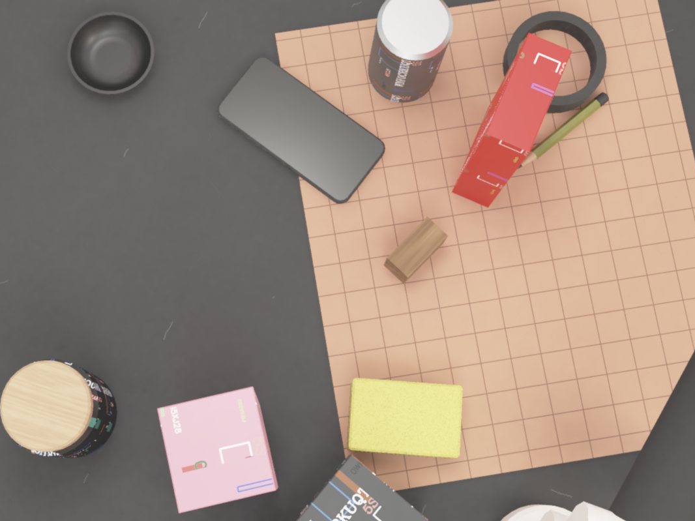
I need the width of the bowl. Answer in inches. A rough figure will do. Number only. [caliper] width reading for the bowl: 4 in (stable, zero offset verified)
4

